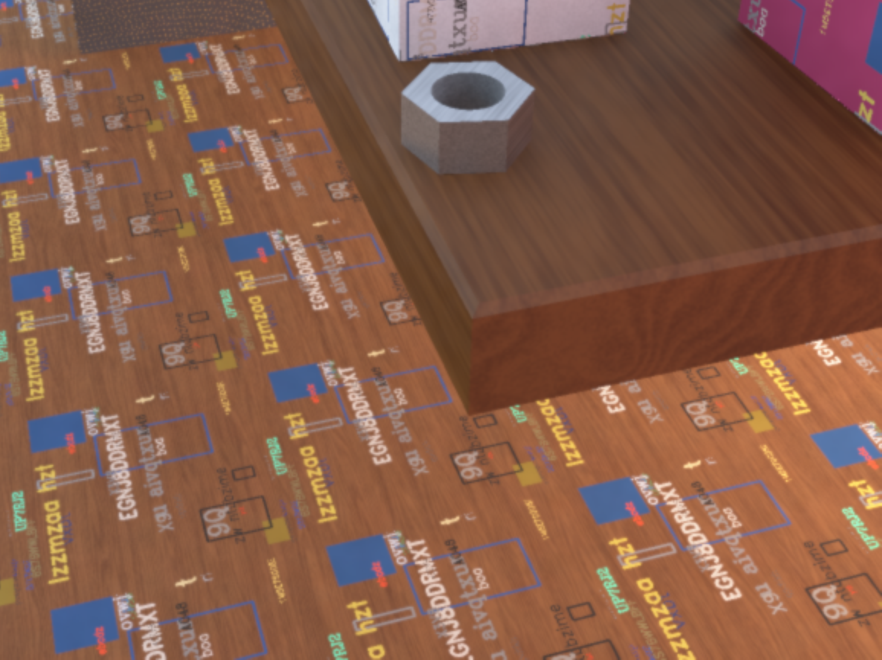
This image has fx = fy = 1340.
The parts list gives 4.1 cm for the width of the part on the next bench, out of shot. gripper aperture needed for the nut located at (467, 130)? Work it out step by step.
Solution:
Distance from the camera ≈ 29.8 cm
Endpoints: (402, 118), (531, 118)
Size in pixels = 531 − 402 = 129 px
Actual size = distance from the camera × size in pixels ÷ focal length = 29.8 × 129 ÷ 1340 = 2.9 cm
